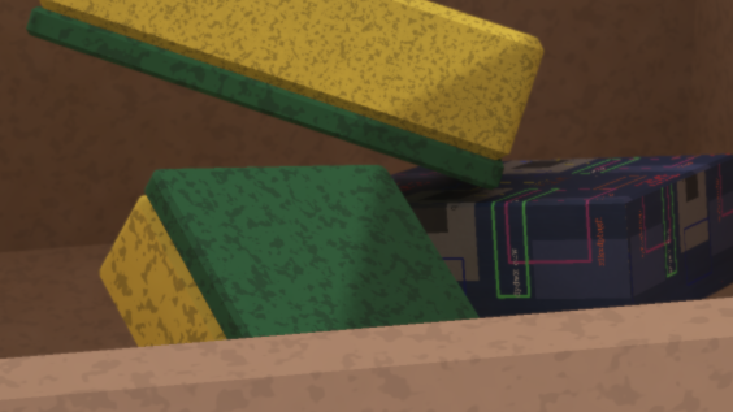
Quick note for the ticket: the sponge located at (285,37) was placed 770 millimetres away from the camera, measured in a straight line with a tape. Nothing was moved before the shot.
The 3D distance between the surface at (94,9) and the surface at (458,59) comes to 93 millimetres.
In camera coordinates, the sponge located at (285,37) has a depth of 770 millimetres.
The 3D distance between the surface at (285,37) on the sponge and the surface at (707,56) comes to 266 millimetres.
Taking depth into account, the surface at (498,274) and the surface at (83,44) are 121 millimetres apart.
